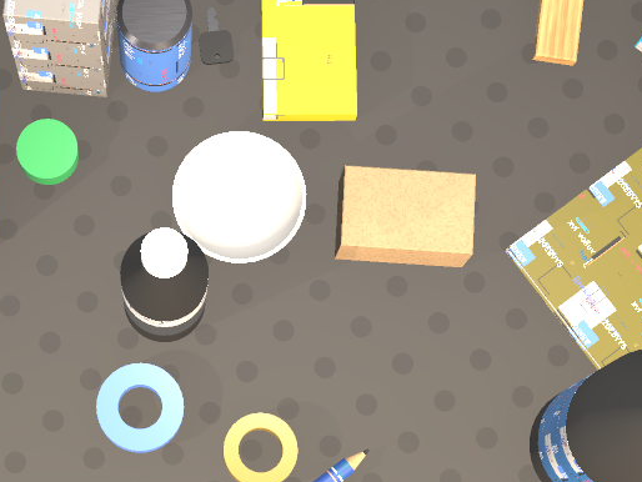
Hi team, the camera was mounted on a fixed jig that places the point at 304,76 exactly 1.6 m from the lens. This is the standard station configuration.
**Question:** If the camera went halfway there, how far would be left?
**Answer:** 0.8 m

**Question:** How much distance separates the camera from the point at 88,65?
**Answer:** 1.52 m

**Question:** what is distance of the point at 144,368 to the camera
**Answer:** 1.56 m

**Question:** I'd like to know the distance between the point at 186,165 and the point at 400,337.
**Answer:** 0.19 m

